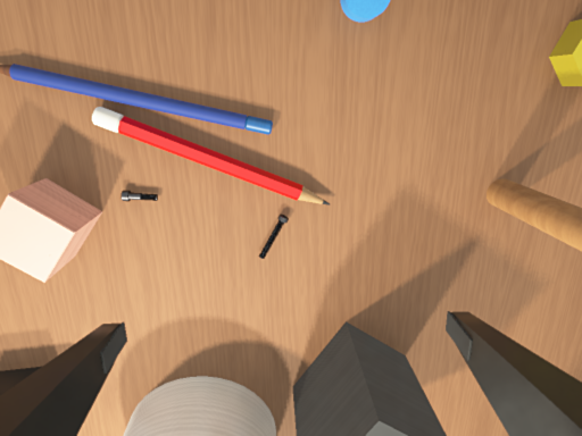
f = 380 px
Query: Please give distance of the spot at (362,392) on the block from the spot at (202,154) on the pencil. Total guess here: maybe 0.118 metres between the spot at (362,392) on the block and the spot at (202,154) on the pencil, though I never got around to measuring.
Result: Straight line: 0.149 metres.
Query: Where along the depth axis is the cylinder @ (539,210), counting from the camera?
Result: 0.184 metres from the camera.
